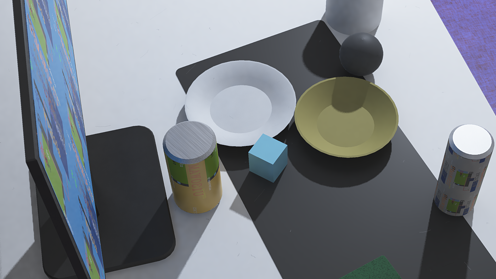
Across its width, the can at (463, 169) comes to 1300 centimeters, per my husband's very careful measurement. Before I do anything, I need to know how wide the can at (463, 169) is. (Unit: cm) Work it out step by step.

1300 centimeters can't be right, so I'll go by the picture.
Depth ~ 98.9 cm
Opposite edges: (441, 164), (484, 176)
Apparent size = sqrt((484 - 441)**2 + (176 - 164)**2) = 45 px
Focal length ~ 810 px
True size = depth * apparent size / focal length = 98.9 * 45 / 810 = 5.5 cm
